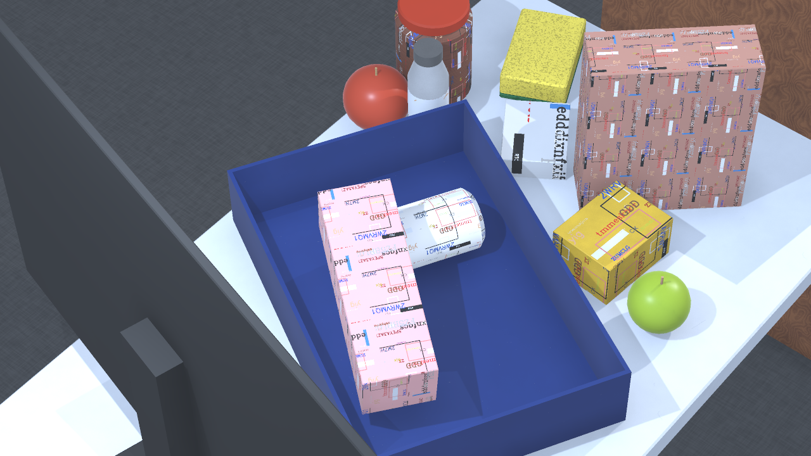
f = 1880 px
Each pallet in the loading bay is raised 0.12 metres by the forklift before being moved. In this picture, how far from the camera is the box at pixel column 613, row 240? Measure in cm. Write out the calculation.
Real size ≈ 10.6 cm
Opposite edges: (572, 273), (653, 205)
Size in pixels = √((653 - 572)² + (273 - 205)²) = 106 px
Depth = focal length · real size / size in pixels = 1880 · 10.6 / 106 = 188.0 cm
